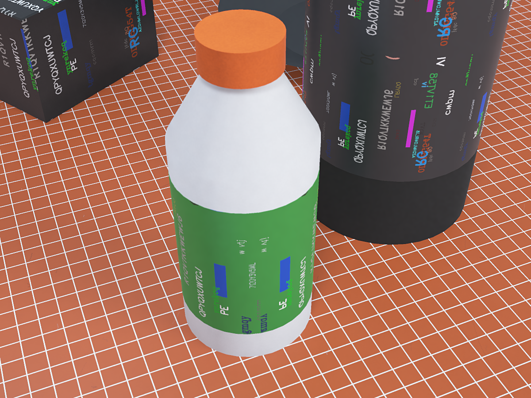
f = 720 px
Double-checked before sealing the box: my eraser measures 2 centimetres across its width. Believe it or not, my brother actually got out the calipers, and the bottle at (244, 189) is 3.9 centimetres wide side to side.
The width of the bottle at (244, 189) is 3.9 centimetres.
